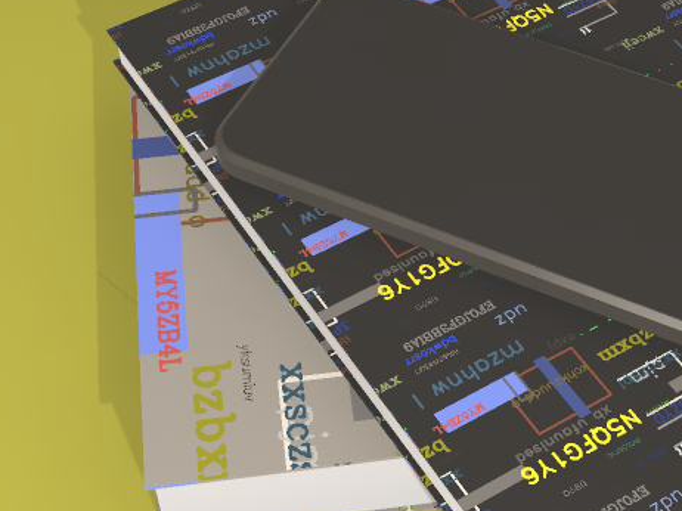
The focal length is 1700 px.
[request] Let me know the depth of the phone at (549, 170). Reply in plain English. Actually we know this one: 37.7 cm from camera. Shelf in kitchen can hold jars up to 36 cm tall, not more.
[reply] 37.7 cm.
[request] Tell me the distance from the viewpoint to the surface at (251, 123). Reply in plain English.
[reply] That's 39 cm.
